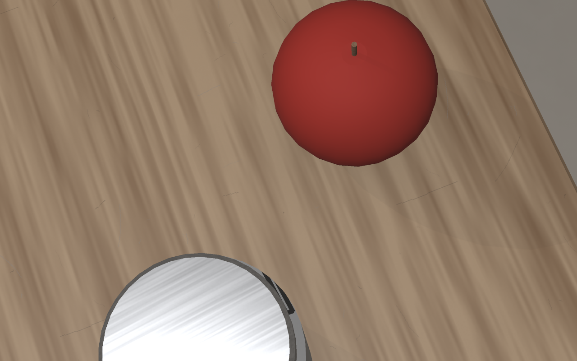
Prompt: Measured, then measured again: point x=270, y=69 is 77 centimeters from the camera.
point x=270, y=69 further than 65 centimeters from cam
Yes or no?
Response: yes

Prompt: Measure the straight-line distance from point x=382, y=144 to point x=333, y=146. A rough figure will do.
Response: I get 3 centimeters.

